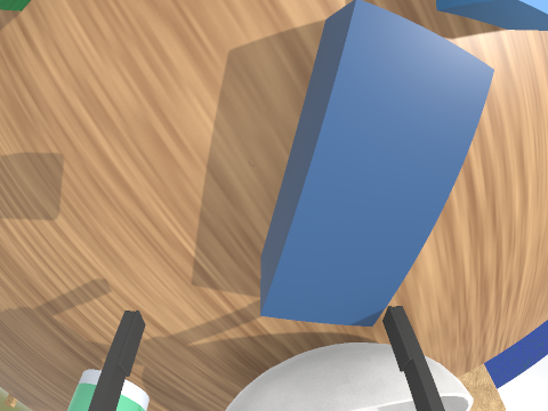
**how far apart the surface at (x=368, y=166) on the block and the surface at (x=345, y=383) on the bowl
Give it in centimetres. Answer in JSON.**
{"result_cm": 8.9}

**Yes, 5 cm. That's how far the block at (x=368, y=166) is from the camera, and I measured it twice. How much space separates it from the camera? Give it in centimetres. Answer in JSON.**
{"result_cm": 5}

